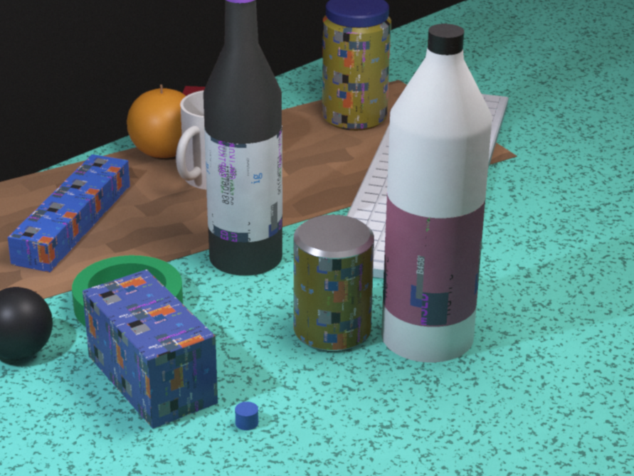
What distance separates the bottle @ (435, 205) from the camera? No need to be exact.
About 119 cm
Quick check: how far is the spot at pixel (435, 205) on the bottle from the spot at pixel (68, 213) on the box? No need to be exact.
About 43 cm
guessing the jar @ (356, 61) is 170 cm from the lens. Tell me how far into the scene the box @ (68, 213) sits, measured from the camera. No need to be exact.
About 144 cm
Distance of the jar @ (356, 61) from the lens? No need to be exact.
About 163 cm
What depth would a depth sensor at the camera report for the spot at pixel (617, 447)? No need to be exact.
About 118 cm
